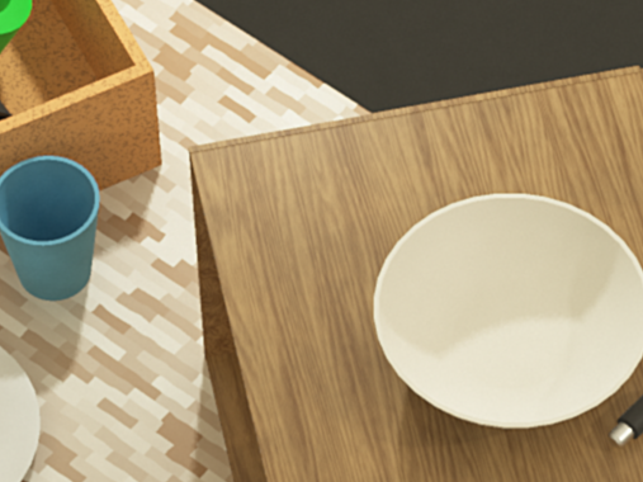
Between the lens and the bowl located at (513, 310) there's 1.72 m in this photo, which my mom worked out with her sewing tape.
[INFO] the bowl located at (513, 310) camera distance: 1.72 m
